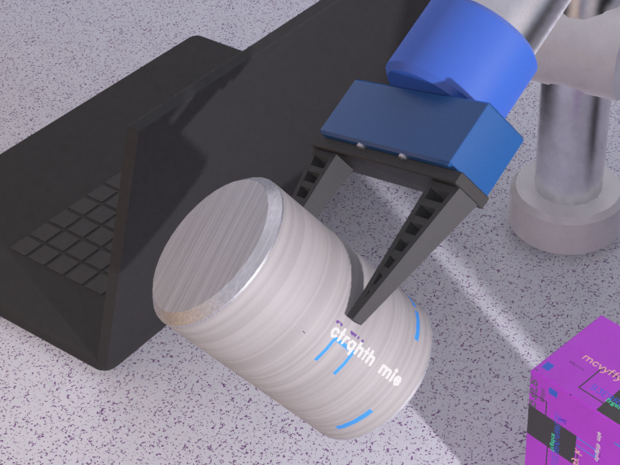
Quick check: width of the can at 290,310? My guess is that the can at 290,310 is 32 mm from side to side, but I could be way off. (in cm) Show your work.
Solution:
Depth: about 53.9 cm
Edges: (247, 380), (344, 242)
Span in the image = sqrt((344 - 247)^2 + (380 - 242)^2) = 169 px
Focal length: about 1270 px
Actual span = depth * span in the image / focal length = 53.9 * 169 / 1270 = 7.2 cm
